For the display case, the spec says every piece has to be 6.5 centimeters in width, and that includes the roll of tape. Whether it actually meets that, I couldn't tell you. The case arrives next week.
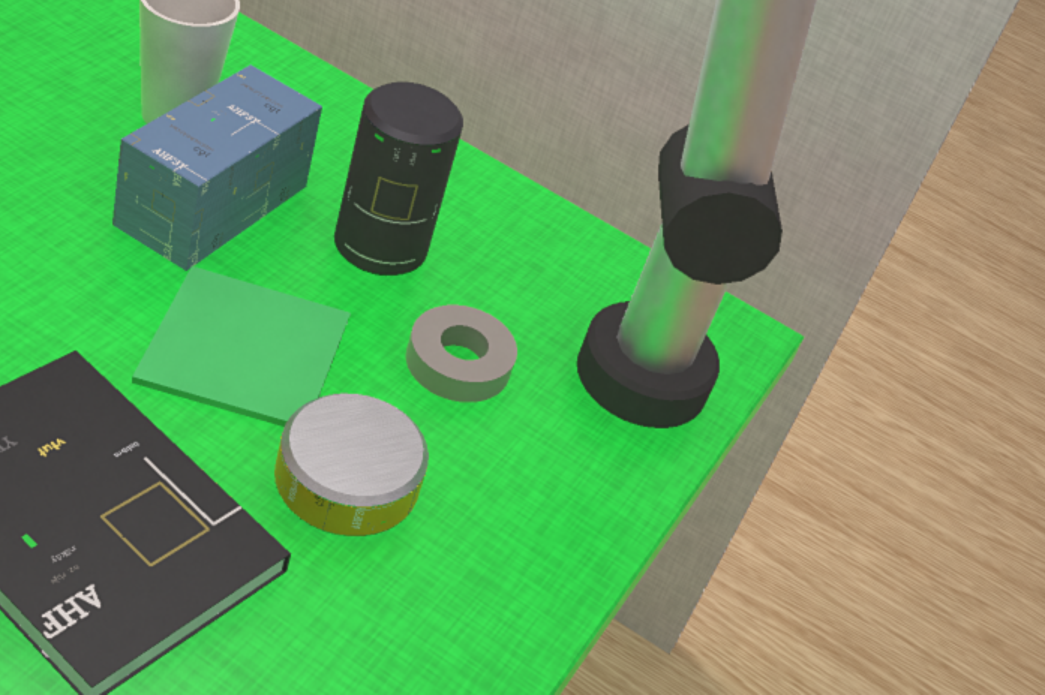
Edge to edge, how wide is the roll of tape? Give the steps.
Distance: about 95.1 cm
Edges: (411, 337), (512, 370)
Span in pixels = sqrt((512 - 411)^2 + (370 - 337)^2) = 106 px
Focal length: about 1480 px
Real span = distance * span in pixels / focal length = 95.1 * 106 / 1480 = 6.8 cm
